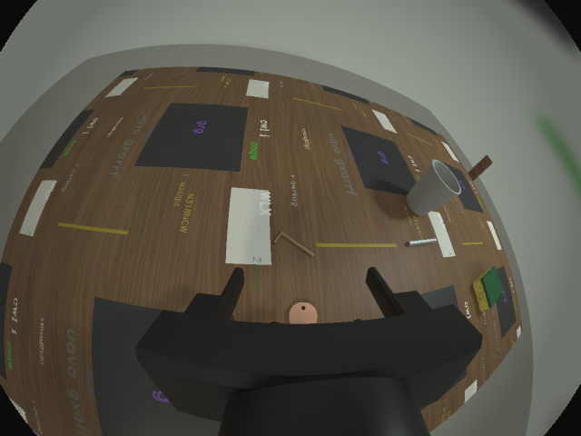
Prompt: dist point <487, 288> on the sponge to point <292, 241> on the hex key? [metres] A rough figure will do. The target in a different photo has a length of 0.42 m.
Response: 0.36 m

